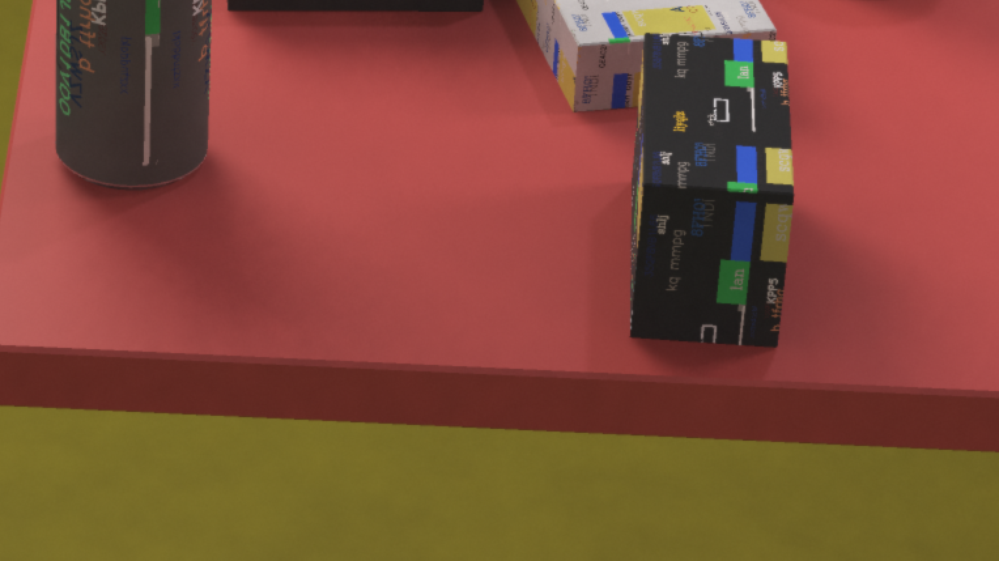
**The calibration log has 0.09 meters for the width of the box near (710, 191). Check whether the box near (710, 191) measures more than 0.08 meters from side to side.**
Yes.

